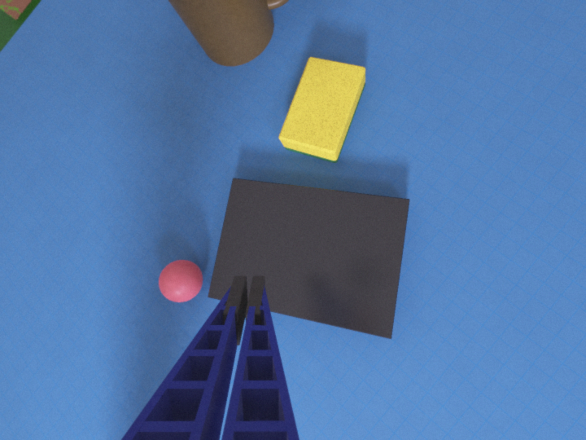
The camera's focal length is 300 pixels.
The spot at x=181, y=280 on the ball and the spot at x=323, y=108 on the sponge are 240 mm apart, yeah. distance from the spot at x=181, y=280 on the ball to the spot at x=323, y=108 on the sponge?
Straight line: 240 mm.
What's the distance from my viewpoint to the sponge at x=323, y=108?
330 mm.
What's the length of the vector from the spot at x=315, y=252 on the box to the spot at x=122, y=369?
It comes to 278 mm.
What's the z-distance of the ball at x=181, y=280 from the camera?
The camera is 322 mm from the ball at x=181, y=280.
